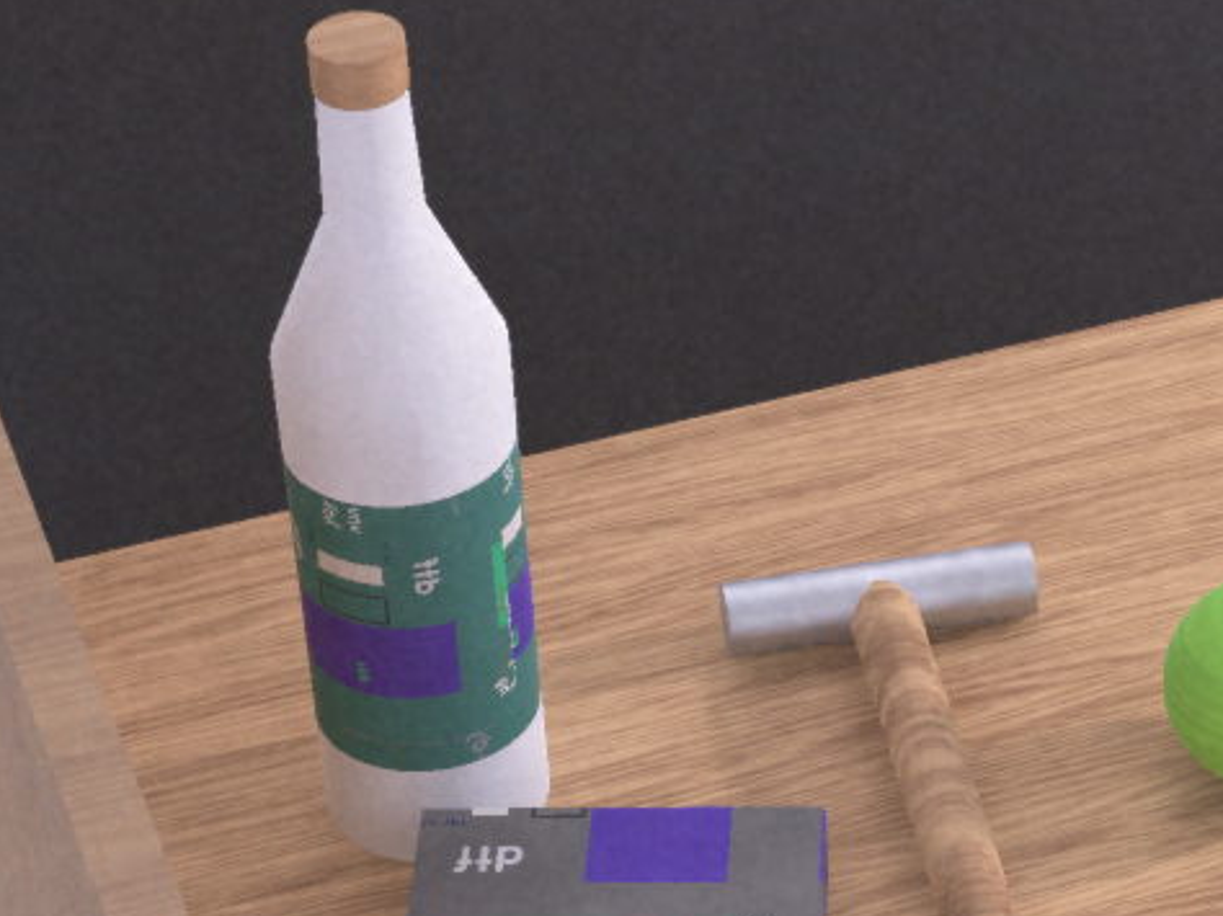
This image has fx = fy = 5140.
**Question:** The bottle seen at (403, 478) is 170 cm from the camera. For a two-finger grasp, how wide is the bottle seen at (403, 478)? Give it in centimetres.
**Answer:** 8 cm

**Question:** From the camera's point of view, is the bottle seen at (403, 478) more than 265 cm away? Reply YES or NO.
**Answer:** NO

